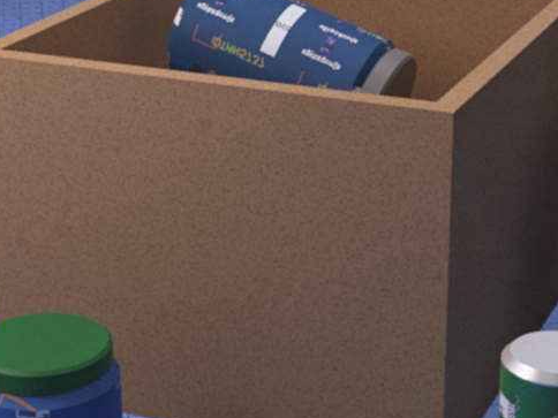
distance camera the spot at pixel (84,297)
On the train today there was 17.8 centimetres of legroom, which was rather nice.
94.5 centimetres
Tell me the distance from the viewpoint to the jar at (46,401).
80.4 centimetres
